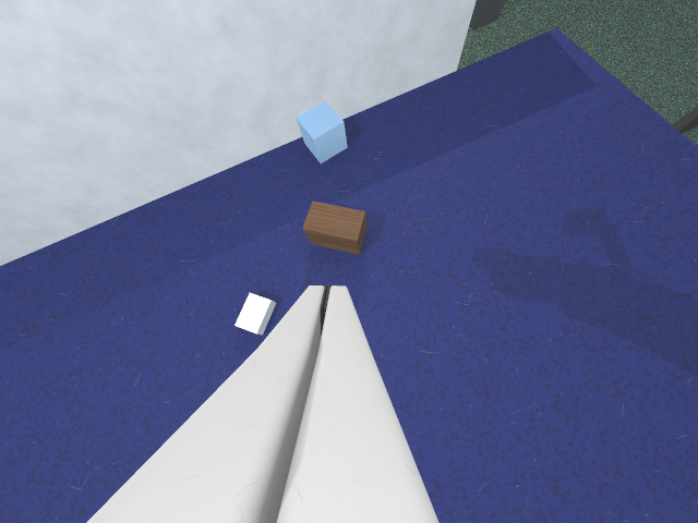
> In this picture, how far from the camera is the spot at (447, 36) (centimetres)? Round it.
70 centimeters.
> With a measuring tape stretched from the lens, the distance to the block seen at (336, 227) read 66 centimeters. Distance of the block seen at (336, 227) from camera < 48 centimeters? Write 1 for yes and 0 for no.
0
